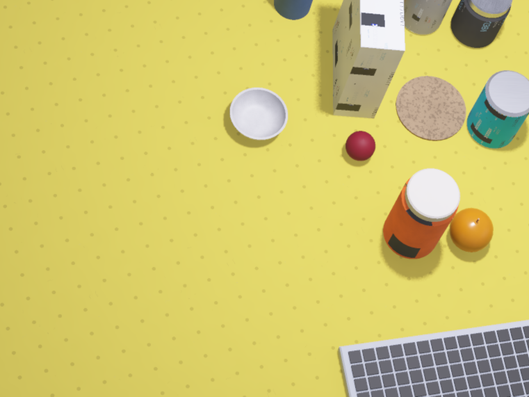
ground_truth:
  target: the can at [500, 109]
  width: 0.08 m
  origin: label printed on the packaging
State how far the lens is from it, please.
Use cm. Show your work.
Actual size ≈ 8.0 cm, as given
Endpoints: (479, 95), (522, 123)
Size in pixels = √((522 - 479)² + (123 - 95)²) = 51 px
Focal length ≈ 1550 px
Depth = focal length · actual size / size in pixels = 1550 · 8.0 / 51 = 243.1 cm
